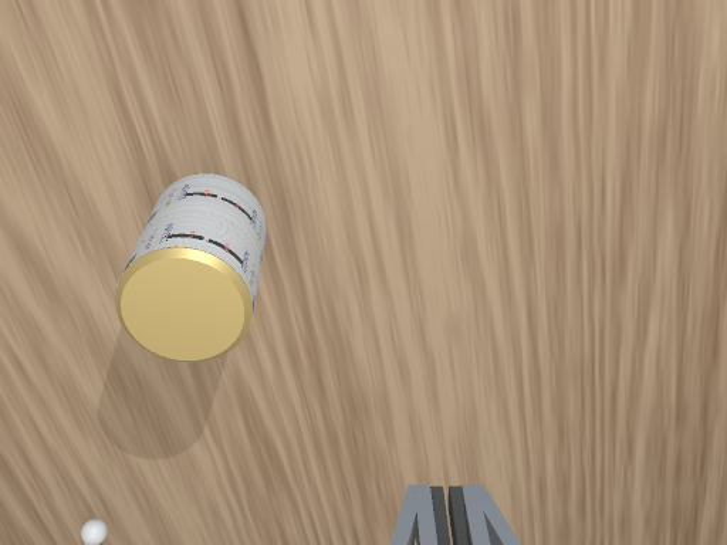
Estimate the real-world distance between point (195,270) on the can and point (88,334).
About 0.19 metres
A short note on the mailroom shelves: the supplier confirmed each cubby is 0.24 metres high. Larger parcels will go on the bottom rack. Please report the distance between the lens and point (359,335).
About 0.54 metres
